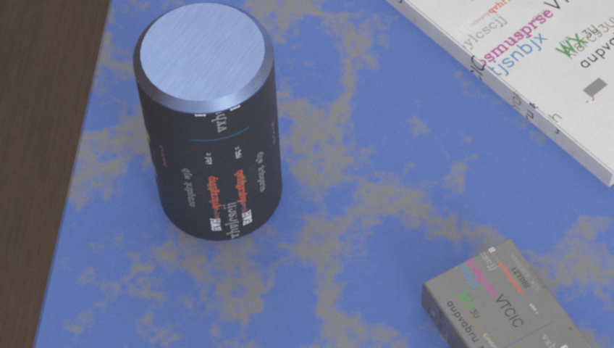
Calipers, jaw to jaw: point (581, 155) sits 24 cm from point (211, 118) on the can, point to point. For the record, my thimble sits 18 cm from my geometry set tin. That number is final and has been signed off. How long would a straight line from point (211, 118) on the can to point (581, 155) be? That's given as 24 cm.
